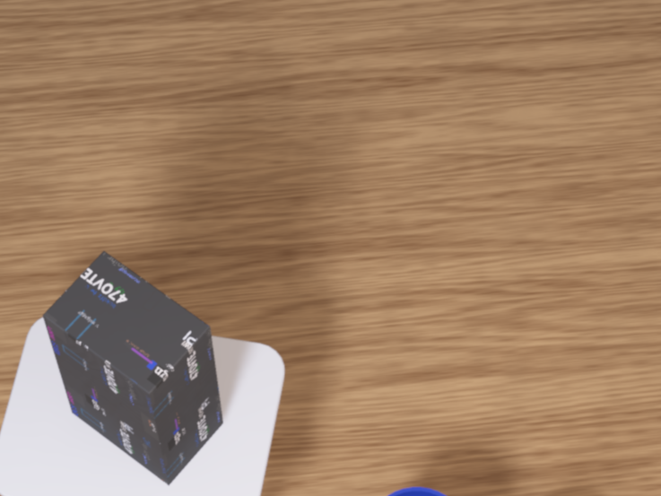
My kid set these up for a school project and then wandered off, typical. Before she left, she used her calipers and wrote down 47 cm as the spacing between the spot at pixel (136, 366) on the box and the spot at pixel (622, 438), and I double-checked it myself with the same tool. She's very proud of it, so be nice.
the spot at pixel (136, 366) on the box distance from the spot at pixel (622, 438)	47 cm
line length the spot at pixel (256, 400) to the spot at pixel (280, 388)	2 cm
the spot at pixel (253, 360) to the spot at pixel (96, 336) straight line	20 cm
